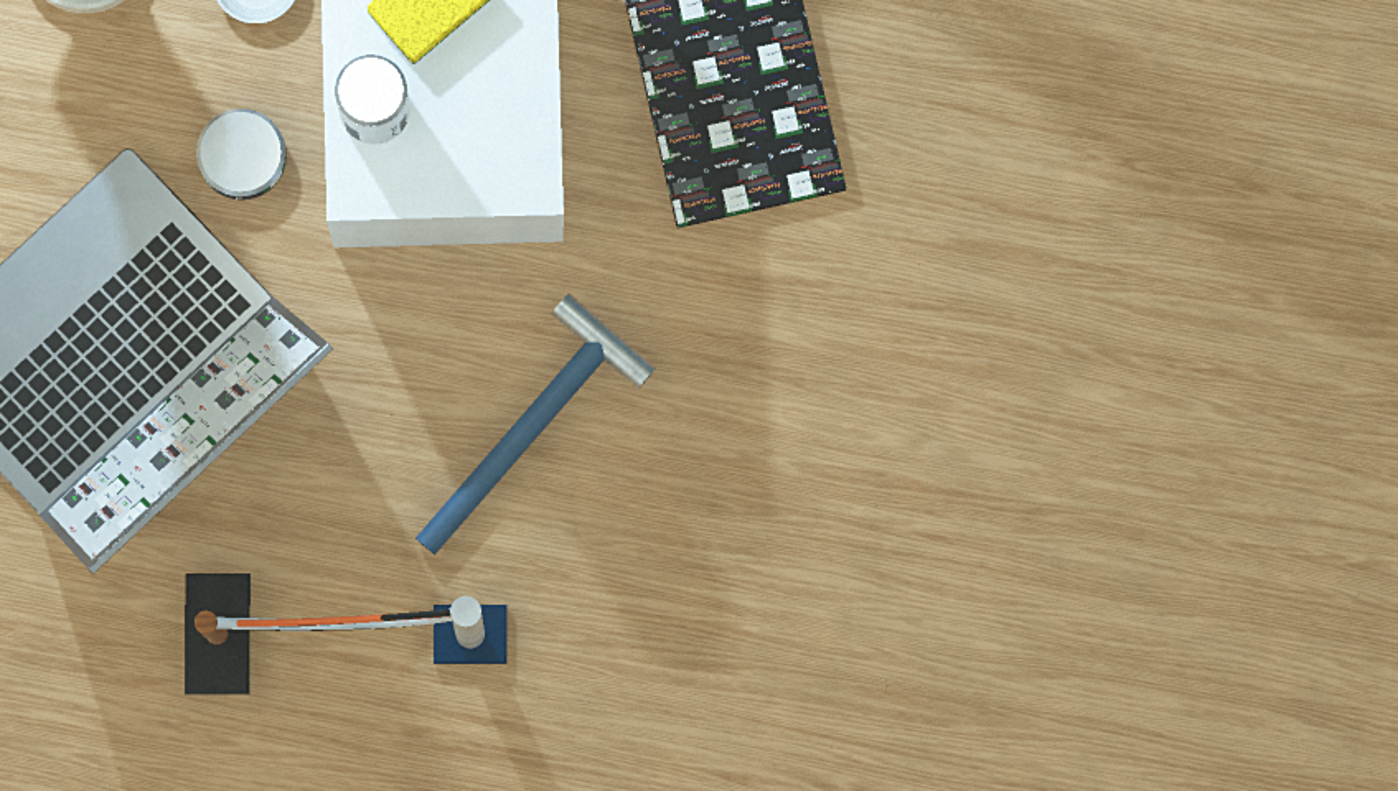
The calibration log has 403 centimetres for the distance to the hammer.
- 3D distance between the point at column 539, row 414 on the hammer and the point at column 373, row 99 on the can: 31 centimetres
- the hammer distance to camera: 403 centimetres
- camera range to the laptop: 403 centimetres
